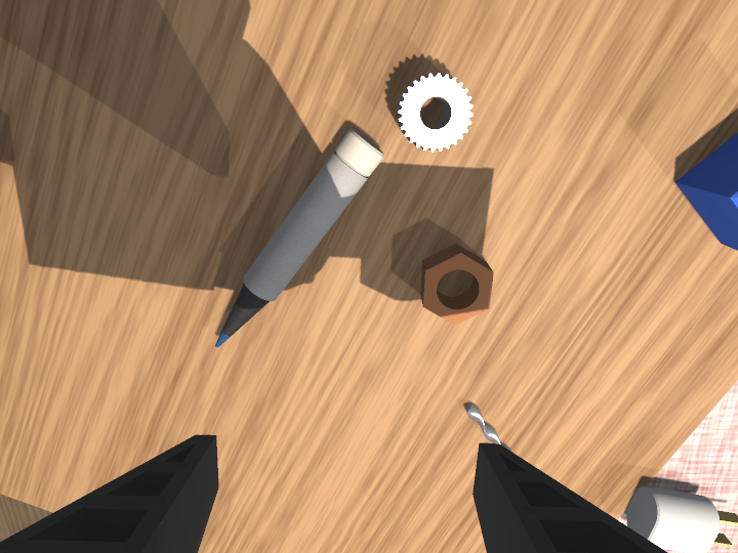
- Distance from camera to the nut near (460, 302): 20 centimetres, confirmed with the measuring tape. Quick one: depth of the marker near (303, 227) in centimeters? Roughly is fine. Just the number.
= 18
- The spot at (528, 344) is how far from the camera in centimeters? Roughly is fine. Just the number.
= 21
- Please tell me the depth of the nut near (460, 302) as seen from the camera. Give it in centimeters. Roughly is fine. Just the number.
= 20
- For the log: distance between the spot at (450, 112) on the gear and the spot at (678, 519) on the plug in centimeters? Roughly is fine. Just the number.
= 21
